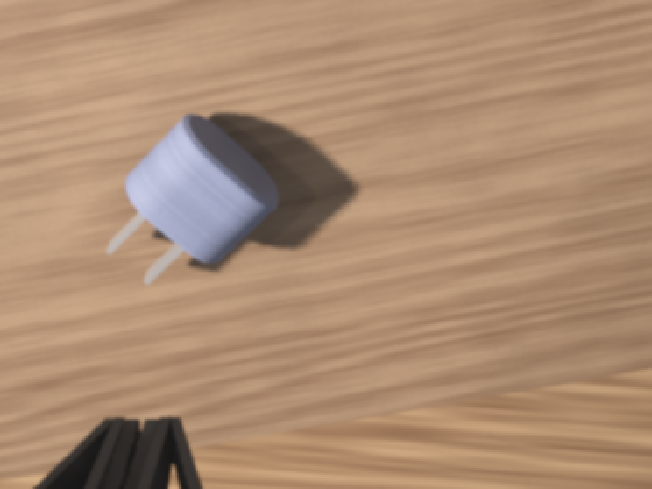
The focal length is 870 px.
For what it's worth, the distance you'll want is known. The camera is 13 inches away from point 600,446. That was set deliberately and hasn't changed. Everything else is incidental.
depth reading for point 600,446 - 13 inches
